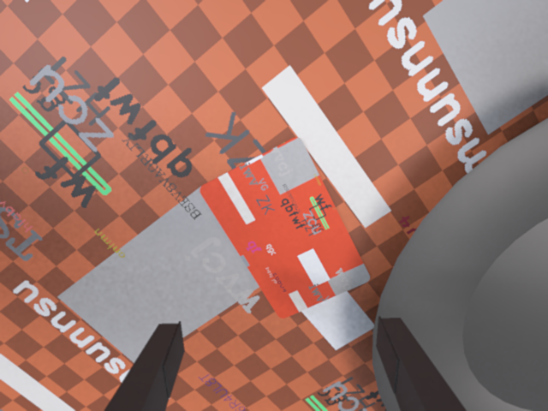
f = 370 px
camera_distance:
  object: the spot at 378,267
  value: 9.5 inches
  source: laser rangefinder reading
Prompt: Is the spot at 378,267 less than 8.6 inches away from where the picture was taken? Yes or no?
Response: No

